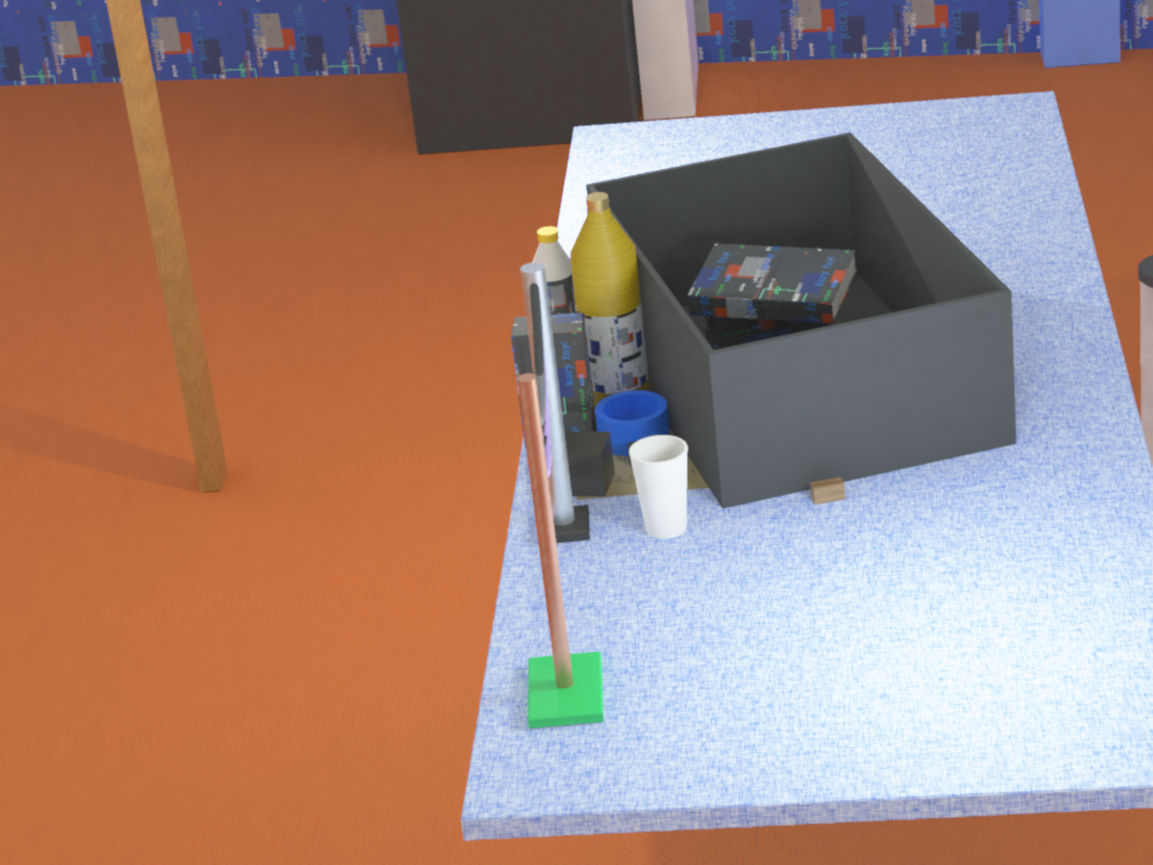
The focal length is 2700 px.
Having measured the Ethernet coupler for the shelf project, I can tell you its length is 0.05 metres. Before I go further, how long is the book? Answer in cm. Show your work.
Depth ≈ 371.2 cm
Endpoints: (696, 279), (848, 287)
Apparent size = √((848 - 696)² + (287 - 279)²) = 152 px
Actual size = depth × apparent size / focal length = 371.2 × 152 / 2700 = 20.9 cm
